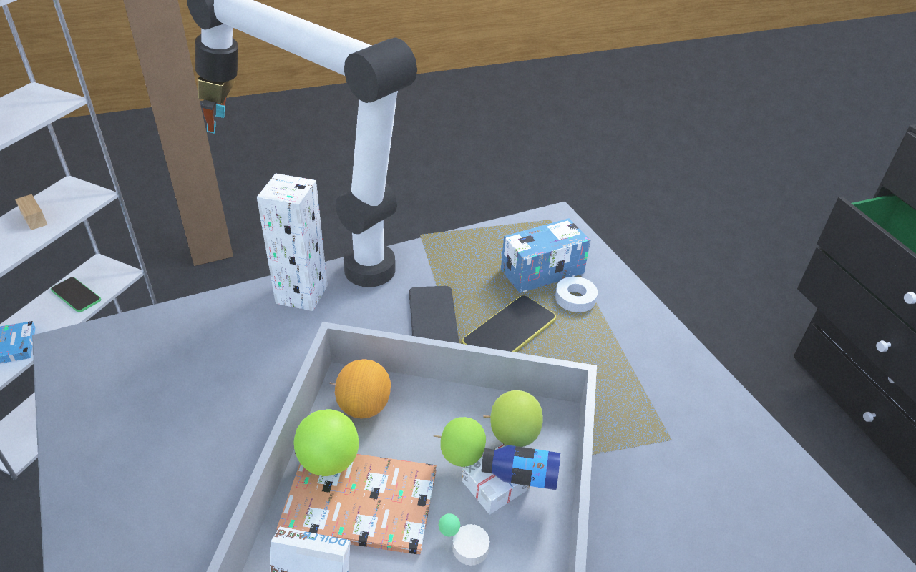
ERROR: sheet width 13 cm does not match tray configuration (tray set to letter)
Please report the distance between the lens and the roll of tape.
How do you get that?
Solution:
Actual size ~ 6.7 cm
Edge pixels: (556, 291), (596, 297)
Size in pixels = sqrt((596 - 556)**2 + (297 - 291)**2) = 40 px
Focal length ~ 730 px
Distance from the camera = focal length * actual size / size in pixels = 730 * 6.7 / 40 = 122.3 cm
